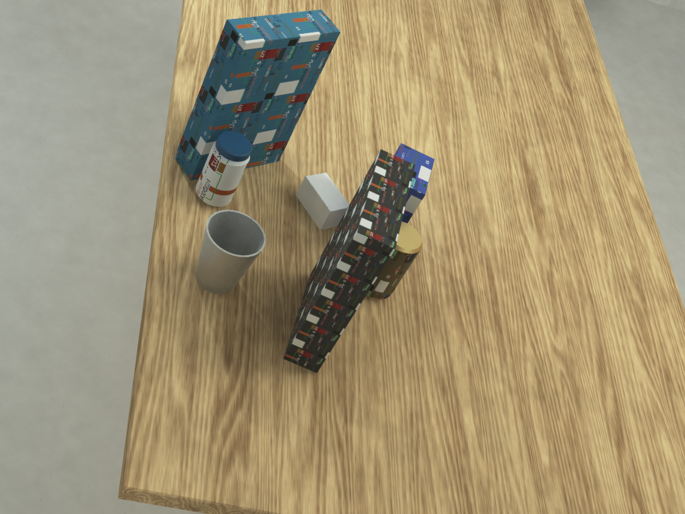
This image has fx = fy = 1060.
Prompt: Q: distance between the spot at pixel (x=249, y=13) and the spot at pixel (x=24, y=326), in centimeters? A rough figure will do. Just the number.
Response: 81

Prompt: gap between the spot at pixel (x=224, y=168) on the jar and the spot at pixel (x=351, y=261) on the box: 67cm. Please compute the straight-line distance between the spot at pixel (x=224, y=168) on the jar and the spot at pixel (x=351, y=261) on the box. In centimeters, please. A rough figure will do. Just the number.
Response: 67

